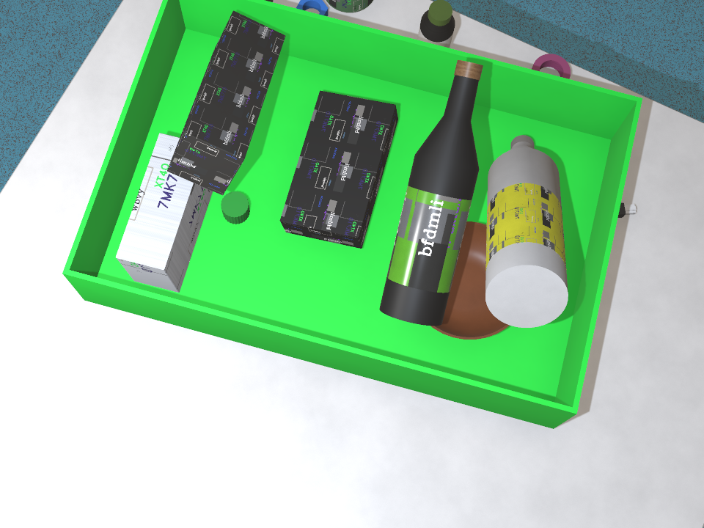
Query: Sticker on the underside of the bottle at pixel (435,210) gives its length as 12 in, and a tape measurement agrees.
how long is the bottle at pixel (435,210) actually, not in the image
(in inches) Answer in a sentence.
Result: It's 12 in long.
